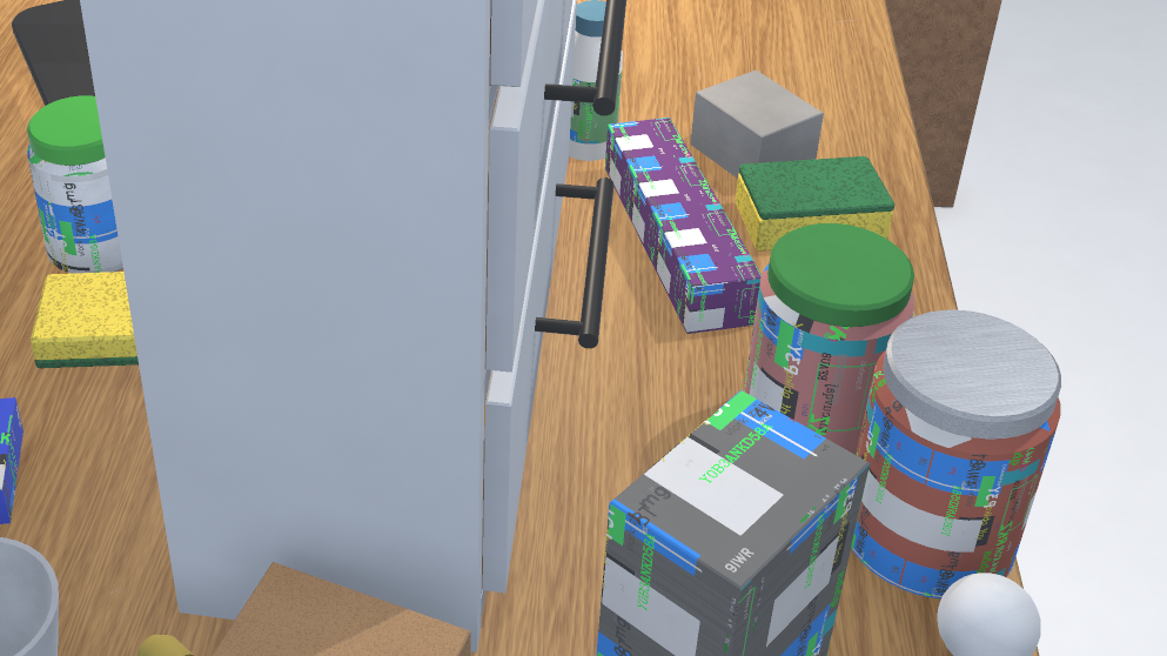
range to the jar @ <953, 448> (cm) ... 73.5
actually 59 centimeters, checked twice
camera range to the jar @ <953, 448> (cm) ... 59
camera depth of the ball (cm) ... 59.3
